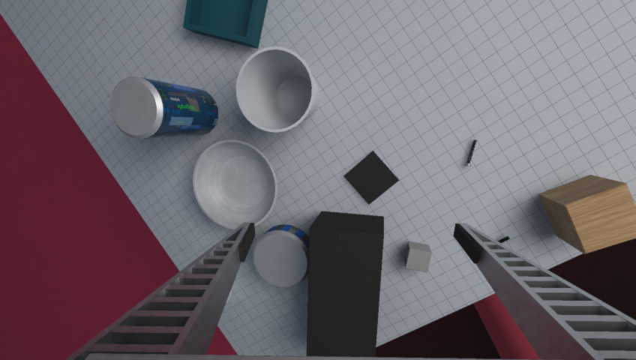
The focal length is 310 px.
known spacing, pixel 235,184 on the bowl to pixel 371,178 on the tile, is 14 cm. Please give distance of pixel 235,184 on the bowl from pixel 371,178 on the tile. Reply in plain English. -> Straight line: 14 cm.
